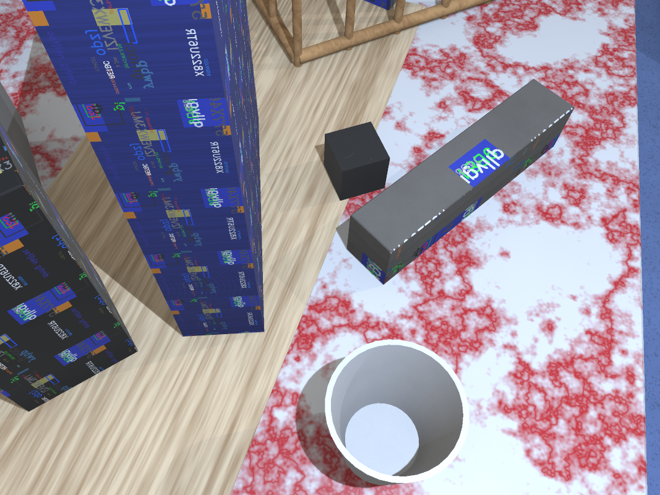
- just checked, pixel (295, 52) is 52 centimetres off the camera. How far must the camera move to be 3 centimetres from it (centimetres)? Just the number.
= 49
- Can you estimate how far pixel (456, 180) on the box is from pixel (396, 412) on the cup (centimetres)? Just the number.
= 16
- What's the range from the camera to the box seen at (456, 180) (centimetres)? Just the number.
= 42
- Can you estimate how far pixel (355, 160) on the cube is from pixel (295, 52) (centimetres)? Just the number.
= 14.2
